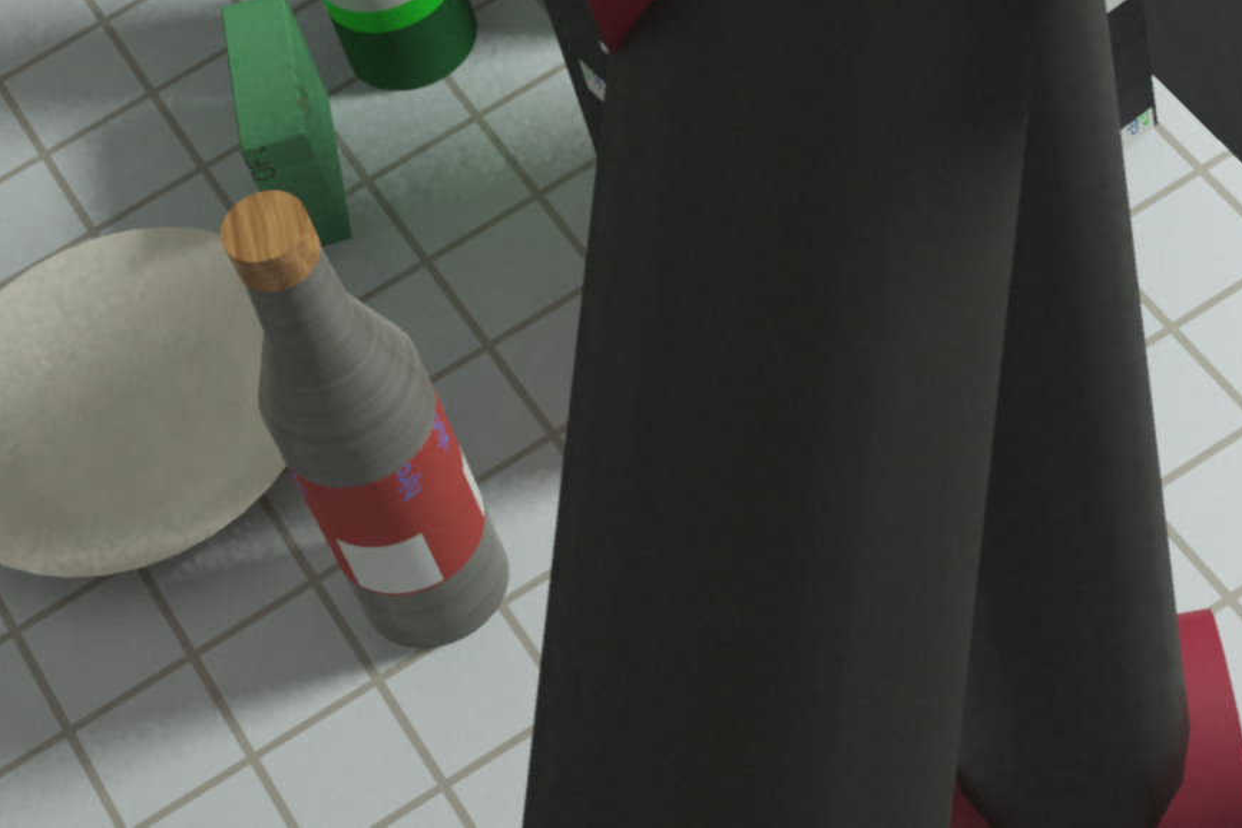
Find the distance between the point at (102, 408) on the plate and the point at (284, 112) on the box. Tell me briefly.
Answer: 14.5 cm
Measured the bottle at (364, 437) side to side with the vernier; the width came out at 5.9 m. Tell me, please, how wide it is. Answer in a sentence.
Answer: It looks closer to 5.9 cm, so I'd double-check that 5.9 m.
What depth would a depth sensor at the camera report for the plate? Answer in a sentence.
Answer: I'd say 134.2 cm.
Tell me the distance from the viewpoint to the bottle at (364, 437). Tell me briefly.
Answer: Around 113.4 cm.
